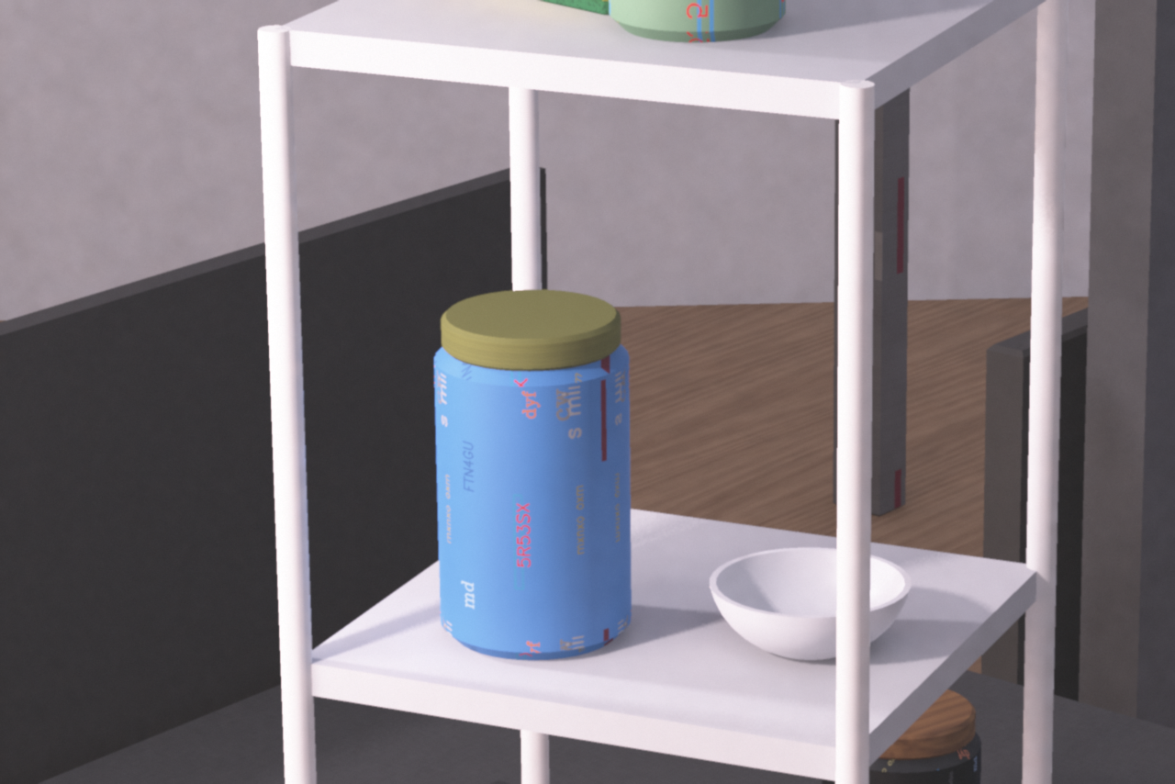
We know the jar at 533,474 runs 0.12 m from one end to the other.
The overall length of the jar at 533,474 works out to 0.12 m.
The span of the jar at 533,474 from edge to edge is 0.06 m.
